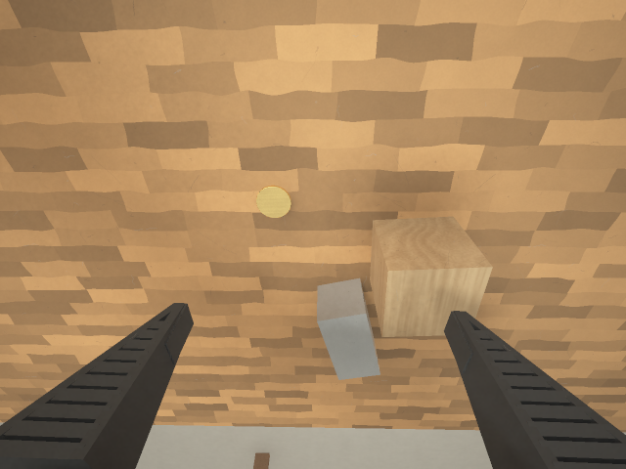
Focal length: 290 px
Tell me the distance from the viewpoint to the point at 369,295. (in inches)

8.2 inches

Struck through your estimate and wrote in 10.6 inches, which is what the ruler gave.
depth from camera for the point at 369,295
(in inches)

10.6 inches

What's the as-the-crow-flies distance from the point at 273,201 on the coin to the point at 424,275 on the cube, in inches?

4.5 inches

